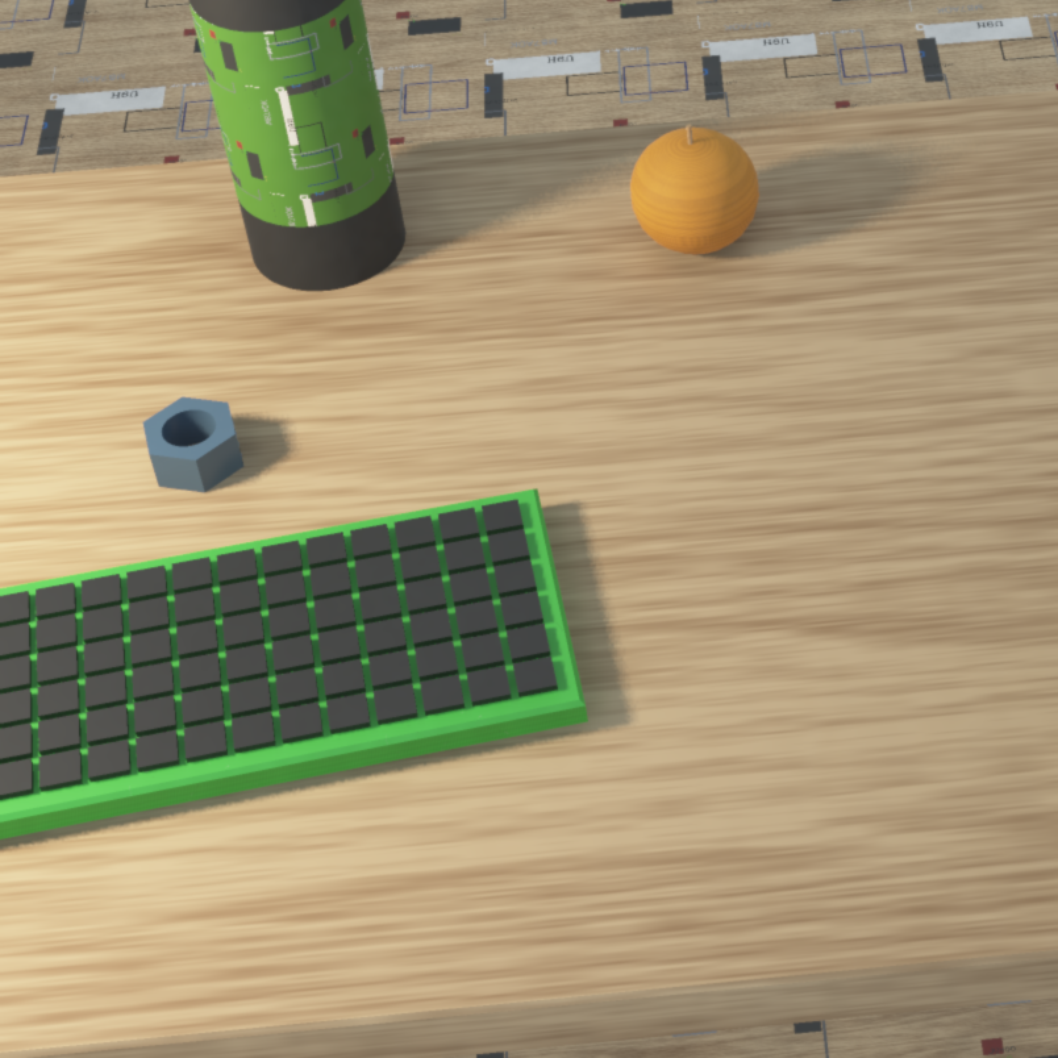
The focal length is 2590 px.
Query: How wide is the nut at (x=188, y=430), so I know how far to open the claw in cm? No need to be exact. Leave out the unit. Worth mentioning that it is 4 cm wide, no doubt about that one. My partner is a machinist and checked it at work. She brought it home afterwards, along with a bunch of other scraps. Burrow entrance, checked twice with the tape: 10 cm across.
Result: 4
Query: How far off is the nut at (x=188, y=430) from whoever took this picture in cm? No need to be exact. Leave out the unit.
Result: 121
